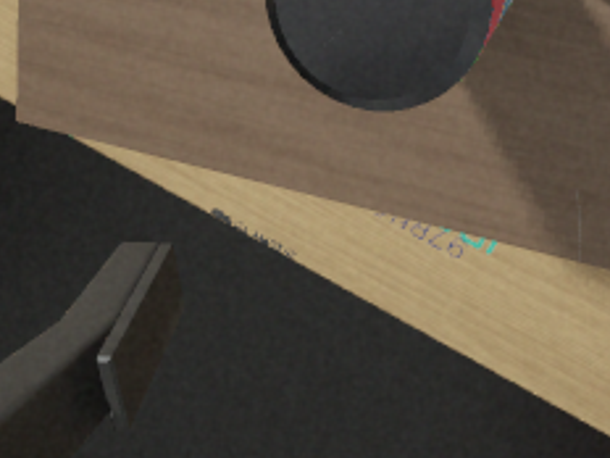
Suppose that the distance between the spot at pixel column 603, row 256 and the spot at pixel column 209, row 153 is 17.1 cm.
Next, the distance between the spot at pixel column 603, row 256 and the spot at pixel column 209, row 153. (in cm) 17.1 cm
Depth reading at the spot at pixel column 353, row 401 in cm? Roughly 158.6 cm
